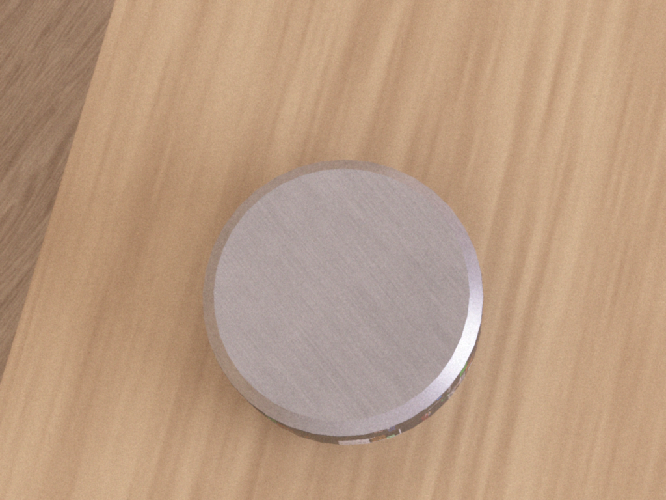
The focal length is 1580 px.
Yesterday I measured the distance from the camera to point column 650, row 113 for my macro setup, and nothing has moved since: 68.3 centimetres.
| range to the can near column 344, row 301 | 62.8 centimetres. |
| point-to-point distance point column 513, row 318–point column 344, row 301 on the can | 8.3 centimetres. |
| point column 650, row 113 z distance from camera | 68.3 centimetres. |
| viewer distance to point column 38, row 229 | 275 centimetres. |
